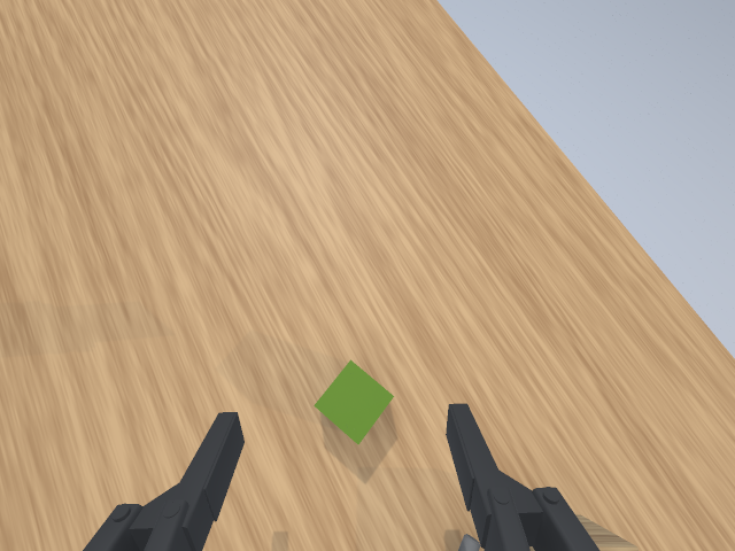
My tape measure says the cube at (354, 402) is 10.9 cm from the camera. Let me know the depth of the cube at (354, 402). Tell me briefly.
10.9 cm from the camera.

